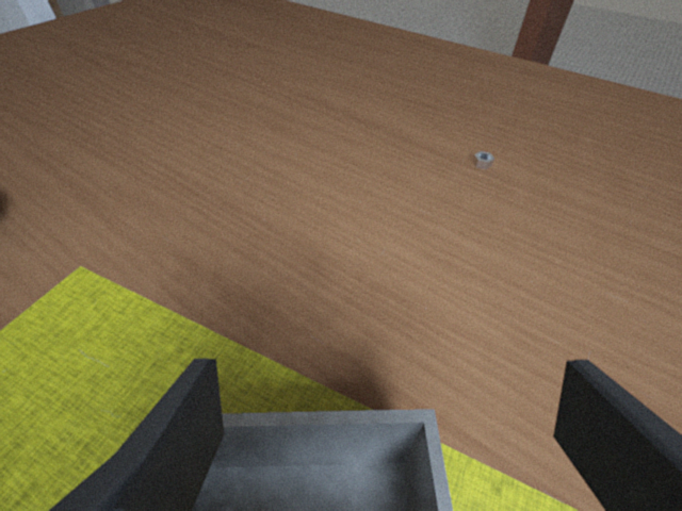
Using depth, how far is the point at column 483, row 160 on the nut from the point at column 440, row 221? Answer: They're about 0.11 m apart.
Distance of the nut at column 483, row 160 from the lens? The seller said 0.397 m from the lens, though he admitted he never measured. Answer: I'd estimate 0.43 m.
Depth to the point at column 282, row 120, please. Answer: Roughly 0.502 m from the viewpoint.
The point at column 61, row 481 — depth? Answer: I'd estimate 0.225 m.
